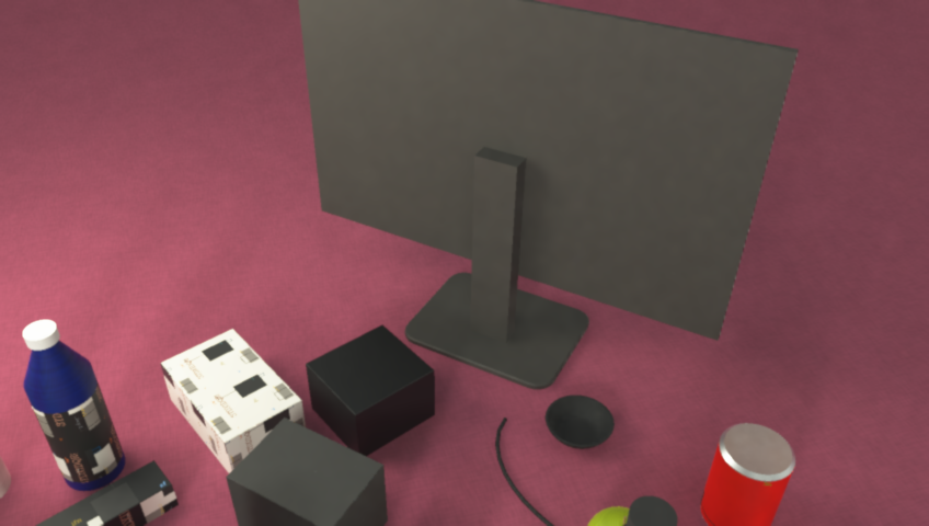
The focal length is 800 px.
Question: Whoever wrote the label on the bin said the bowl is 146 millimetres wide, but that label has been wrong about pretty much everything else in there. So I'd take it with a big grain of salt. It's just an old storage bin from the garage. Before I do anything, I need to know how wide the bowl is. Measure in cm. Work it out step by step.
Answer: Distance: about 94.9 cm
Edge pixels: (546, 421), (614, 421)
Size in the image = 614 - 546 = 68 px
Actual size = distance * size in the image / focal length = 94.9 * 68 / 800 = 8.1 cm
